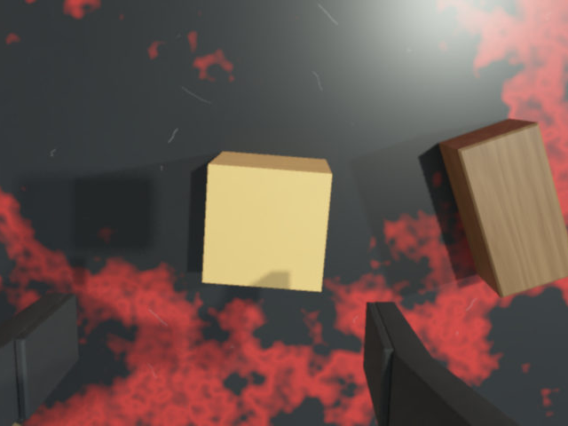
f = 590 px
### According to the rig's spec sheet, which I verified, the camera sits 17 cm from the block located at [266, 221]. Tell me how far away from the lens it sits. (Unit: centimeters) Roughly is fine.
17 cm

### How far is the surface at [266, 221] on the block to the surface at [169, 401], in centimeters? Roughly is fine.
9 cm

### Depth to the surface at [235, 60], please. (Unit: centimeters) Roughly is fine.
20 cm

